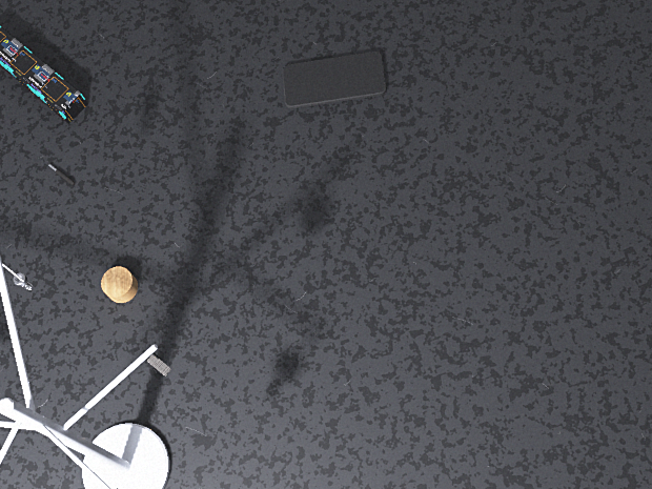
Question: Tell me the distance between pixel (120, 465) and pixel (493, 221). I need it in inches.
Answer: Around 24.2 inches

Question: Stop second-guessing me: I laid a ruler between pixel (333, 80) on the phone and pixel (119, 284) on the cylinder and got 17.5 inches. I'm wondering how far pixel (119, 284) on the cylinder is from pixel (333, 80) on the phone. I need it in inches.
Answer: 17.5 inches

